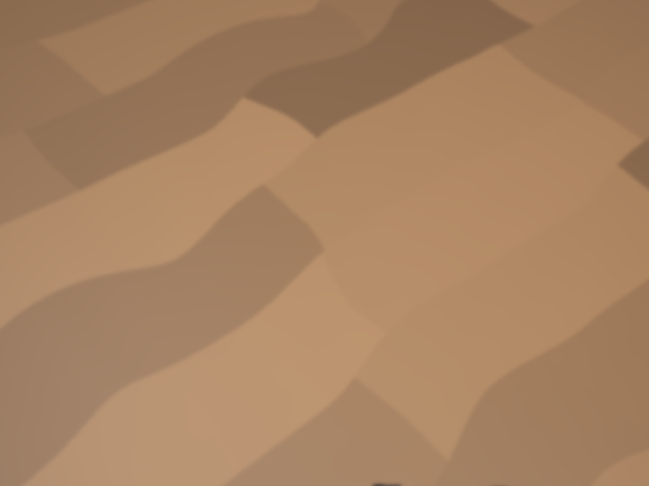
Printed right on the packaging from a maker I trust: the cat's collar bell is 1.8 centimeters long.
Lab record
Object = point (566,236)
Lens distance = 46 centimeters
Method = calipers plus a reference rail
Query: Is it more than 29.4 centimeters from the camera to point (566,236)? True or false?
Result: True.
